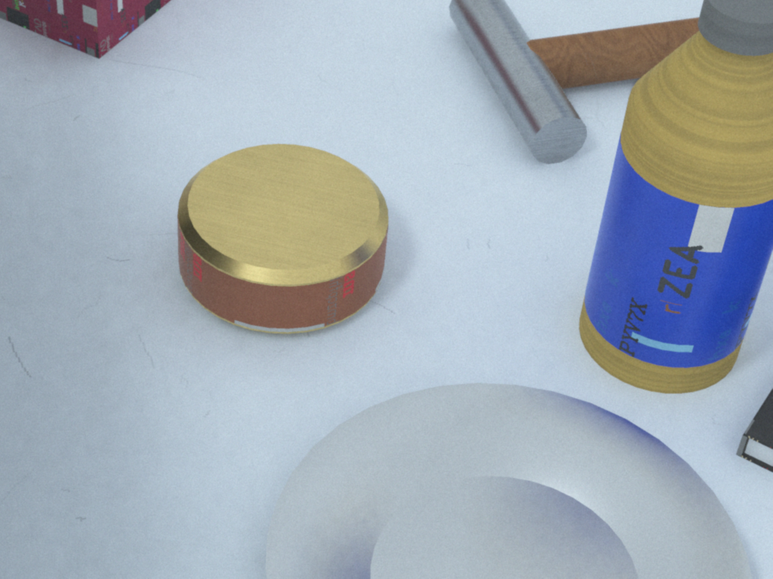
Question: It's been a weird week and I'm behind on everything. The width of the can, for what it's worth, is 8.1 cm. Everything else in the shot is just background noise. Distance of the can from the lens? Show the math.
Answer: Actual size ≈ 8.1 cm (your figure)
Edge pixels: (178, 238), (386, 238)
Apparent size = 386 - 178 = 208 px
Focal length ≈ 1620 px
Depth = focal length · actual size / apparent size = 1620 · 8.1 / 208 = 63.1 cm
